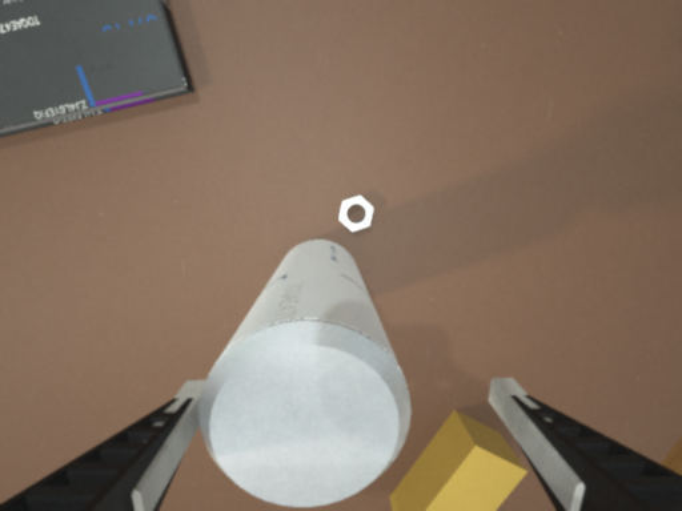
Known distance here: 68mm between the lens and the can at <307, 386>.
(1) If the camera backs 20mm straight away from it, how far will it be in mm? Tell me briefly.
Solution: That would be 88mm.
